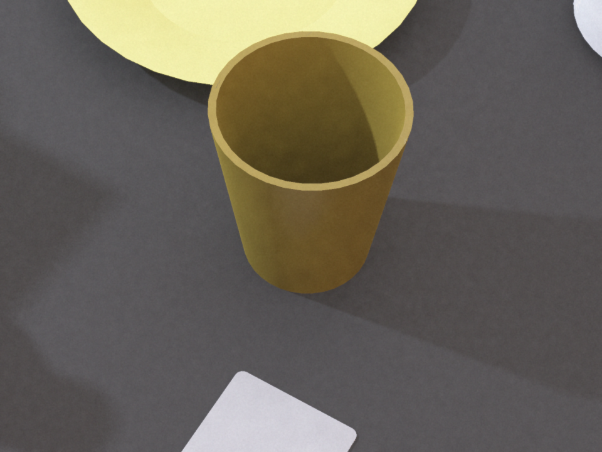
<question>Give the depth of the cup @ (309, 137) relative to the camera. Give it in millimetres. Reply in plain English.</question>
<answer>Relative to the camera, the cup @ (309, 137) sits at a depth of 574 millimetres.</answer>
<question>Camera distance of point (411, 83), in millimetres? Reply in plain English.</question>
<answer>Measured from the camera, point (411, 83) is 636 millimetres away.</answer>
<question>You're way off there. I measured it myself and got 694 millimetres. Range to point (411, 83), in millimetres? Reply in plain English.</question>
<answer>Relative to the camera, point (411, 83) sits at a depth of 694 millimetres.</answer>
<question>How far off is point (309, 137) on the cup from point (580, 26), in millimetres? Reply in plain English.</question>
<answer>A straight line from point (309, 137) on the cup to point (580, 26) would be 170 millimetres long.</answer>
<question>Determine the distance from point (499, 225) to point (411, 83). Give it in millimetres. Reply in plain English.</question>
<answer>The vector from point (499, 225) to point (411, 83) has a length of 93 millimetres.</answer>
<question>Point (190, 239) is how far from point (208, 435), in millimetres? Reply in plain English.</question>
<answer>Measured point to point, point (208, 435) and point (190, 239) are 100 millimetres apart.</answer>
